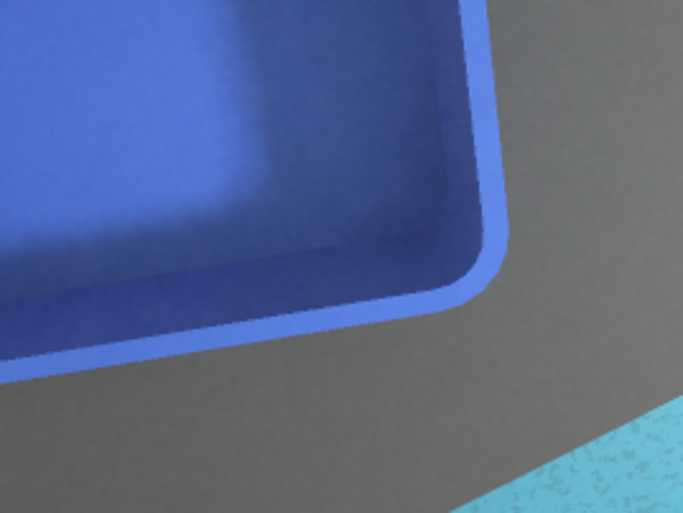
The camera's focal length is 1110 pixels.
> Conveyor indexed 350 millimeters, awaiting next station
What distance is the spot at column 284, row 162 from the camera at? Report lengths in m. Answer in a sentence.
The spot at column 284, row 162 sits about 0.333 m away.
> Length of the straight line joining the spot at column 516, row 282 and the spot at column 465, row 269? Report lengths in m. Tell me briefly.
Approximately 0.056 m.
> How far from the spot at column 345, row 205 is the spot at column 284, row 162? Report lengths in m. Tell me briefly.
Straight line: 0.023 m.
